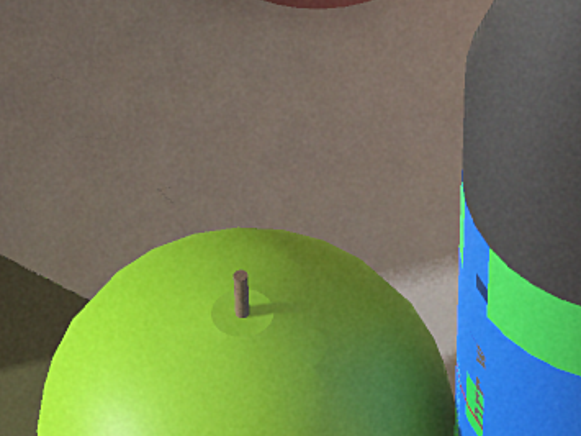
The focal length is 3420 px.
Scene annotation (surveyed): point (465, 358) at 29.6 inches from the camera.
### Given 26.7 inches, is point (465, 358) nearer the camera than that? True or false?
False

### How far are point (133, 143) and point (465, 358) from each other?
Approximately 8 inches

